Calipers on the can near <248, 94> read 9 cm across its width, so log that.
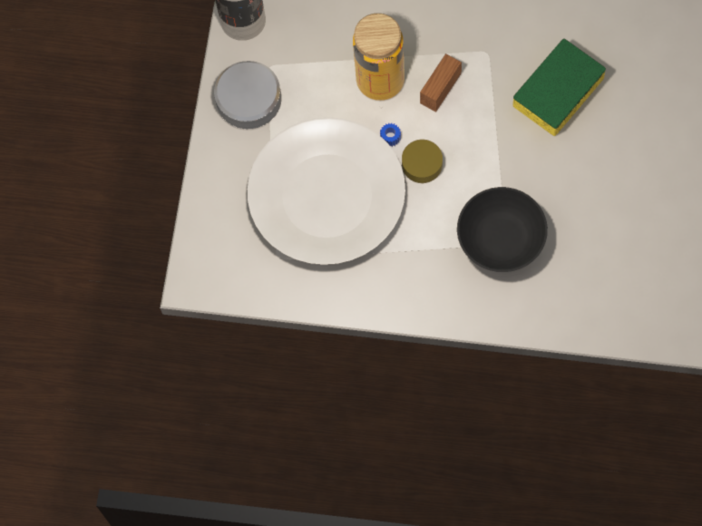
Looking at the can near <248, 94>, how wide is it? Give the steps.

Real span = 9.0 cm (as stated)
No estimate is needed, so the answer is 9.0 cm.
